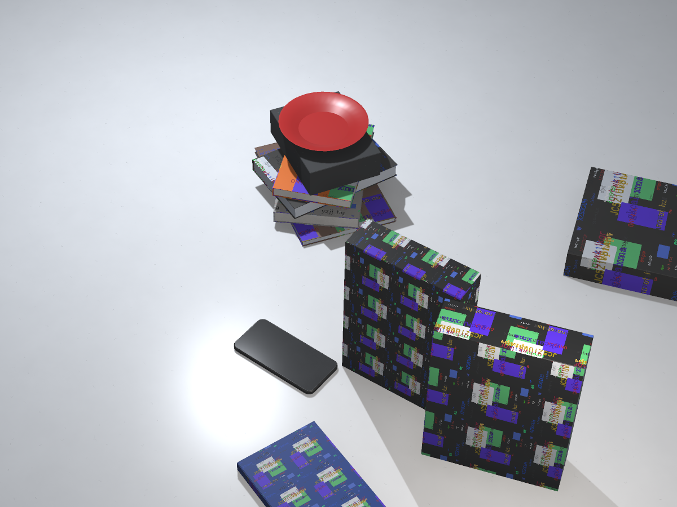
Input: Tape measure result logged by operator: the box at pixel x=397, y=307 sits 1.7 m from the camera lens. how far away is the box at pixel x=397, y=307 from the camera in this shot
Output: 1.7 m
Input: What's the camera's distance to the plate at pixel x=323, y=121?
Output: about 2.01 m
